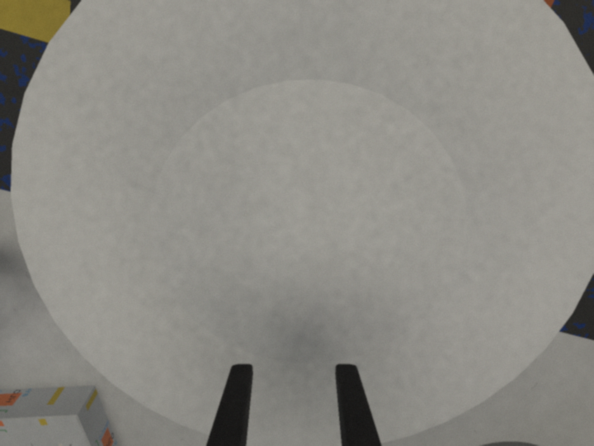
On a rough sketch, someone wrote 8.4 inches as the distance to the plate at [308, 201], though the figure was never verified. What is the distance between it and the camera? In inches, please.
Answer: 7.1 inches
